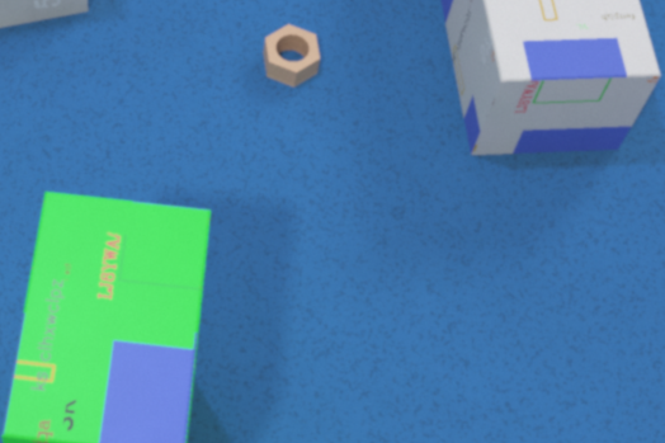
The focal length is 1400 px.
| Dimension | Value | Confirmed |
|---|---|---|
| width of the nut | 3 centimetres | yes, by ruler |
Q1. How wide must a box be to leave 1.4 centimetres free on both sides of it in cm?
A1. 5.8 centimetres

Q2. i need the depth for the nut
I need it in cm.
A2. 74.9 centimetres

